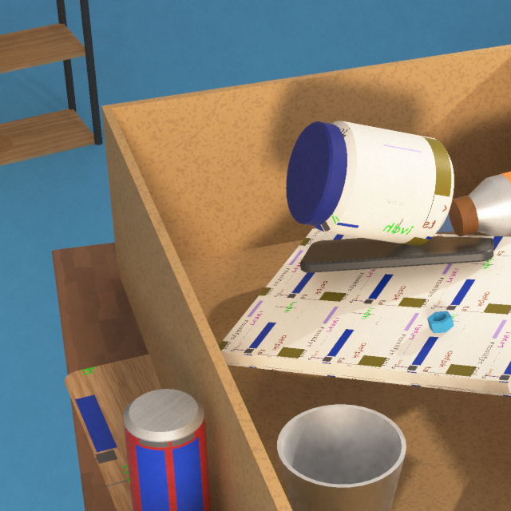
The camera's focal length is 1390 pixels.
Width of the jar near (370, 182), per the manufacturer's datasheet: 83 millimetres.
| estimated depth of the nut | 1004 millimetres |
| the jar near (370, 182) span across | 83 millimetres |
